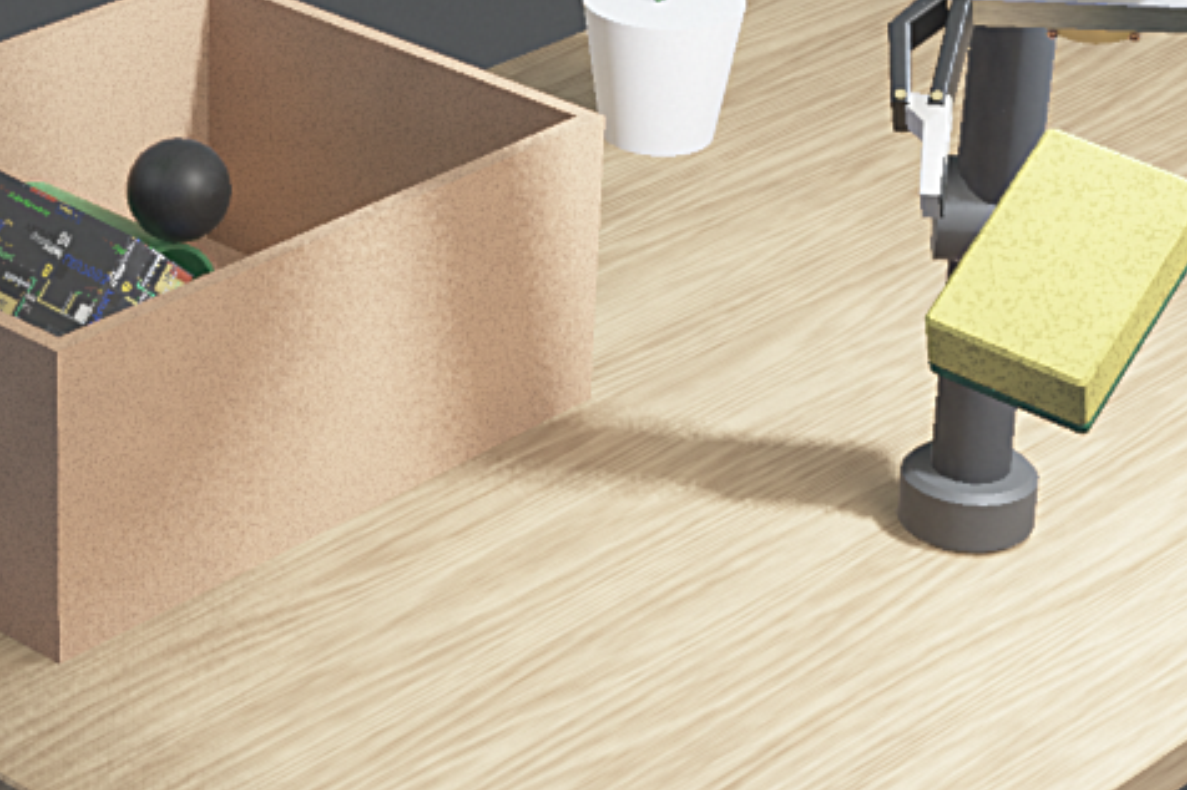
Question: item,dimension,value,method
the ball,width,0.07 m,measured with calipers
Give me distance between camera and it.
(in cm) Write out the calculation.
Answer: Real span ≈ 7.0 cm (your figure)
Edge pixels: (133, 167), (225, 213)
Span in pixels = √((225 − 133)² + (213 − 167)²) = 103 px
Focal length ≈ 4050 px
Depth = focal length × real span ÷ span in pixels = 4050 × 7.0 ÷ 103 = 275.2 cm
